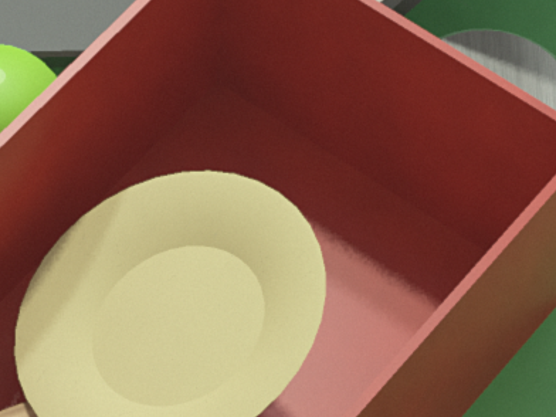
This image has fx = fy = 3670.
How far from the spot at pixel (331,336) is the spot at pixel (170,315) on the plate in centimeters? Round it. ~10cm
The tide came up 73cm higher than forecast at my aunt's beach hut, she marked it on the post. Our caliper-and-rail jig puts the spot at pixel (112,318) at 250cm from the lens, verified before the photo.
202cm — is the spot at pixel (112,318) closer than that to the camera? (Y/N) N
